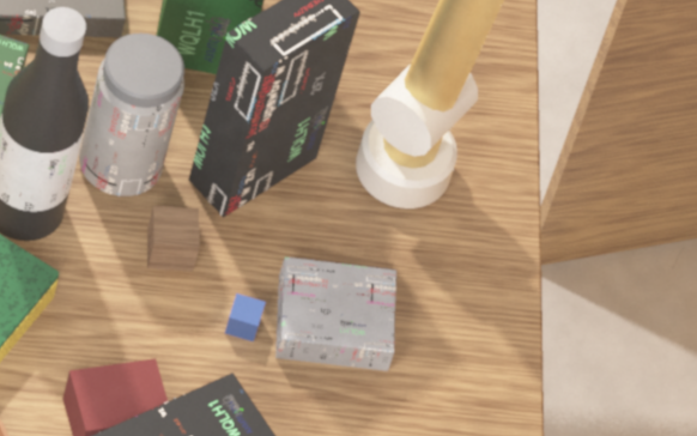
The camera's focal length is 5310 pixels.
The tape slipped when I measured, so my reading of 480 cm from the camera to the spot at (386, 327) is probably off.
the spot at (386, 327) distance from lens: 385 cm.
